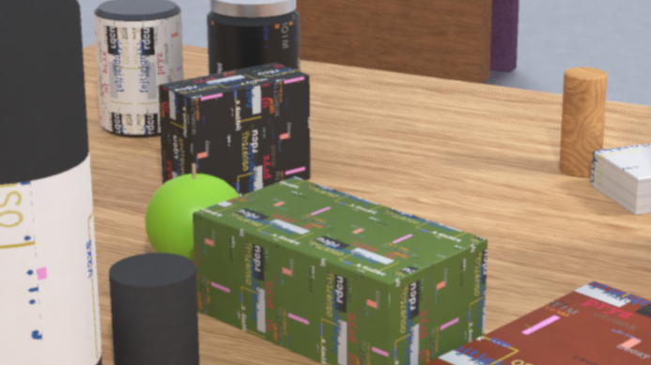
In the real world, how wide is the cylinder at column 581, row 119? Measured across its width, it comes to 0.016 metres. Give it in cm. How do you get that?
Physical span: about 1.6 cm, as given
So the width is 1.6 cm.
